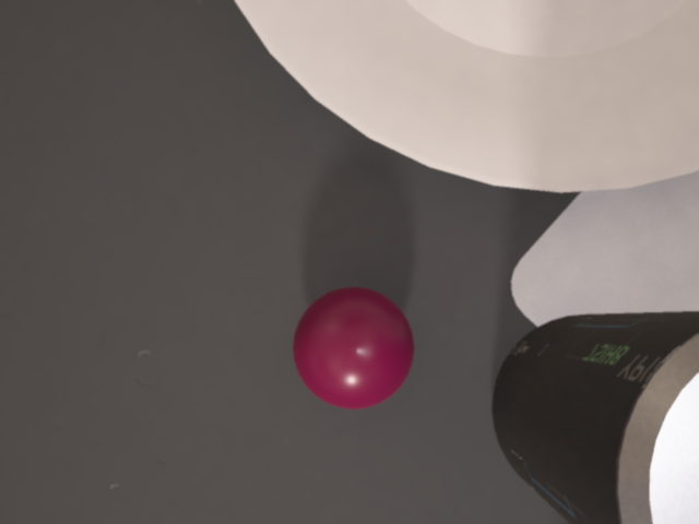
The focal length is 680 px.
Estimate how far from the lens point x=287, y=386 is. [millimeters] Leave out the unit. 244
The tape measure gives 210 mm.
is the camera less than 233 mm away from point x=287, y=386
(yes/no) Yes
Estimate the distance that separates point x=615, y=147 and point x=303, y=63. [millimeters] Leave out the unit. 94
